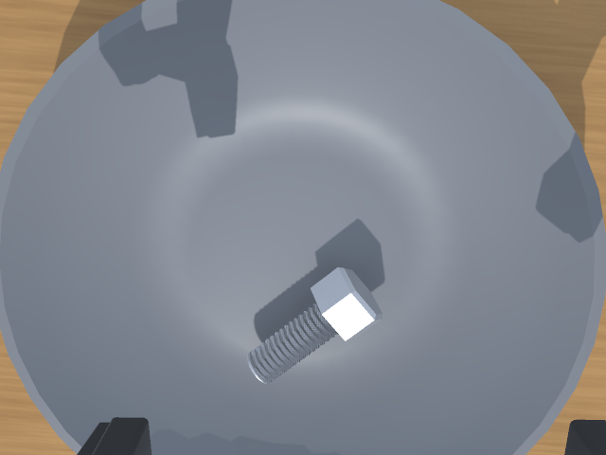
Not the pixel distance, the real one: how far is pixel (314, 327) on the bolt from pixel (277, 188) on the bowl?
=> 4.3 centimeters.
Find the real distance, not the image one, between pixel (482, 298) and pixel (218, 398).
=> 9.1 centimeters.
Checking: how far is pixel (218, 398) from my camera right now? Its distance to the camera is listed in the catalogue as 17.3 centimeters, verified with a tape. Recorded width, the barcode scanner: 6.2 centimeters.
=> 17.3 centimeters.
